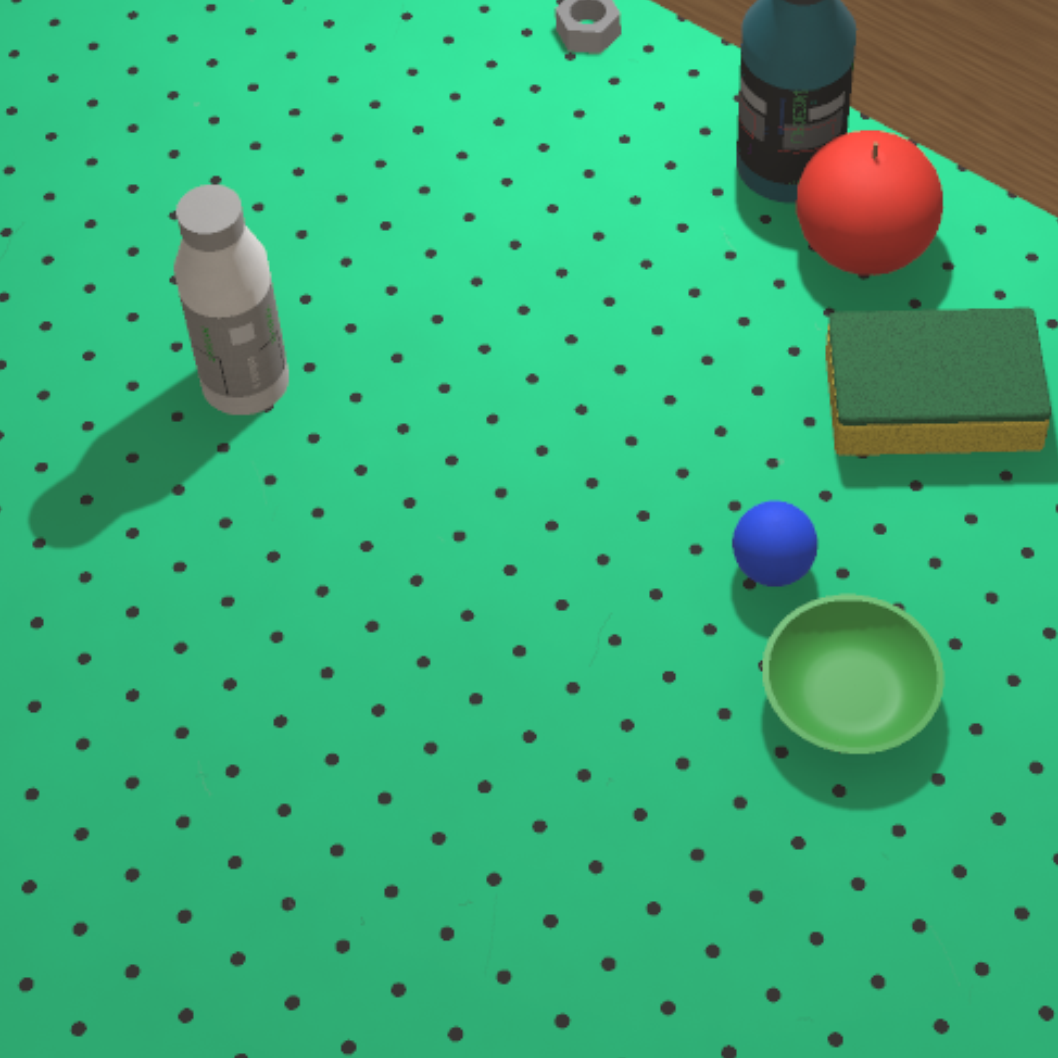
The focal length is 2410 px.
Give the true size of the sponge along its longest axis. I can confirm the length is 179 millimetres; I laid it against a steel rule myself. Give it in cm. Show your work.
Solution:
True size = 17.9 cm (given)
There's nothing to calculate: the length is 17.9 cm.
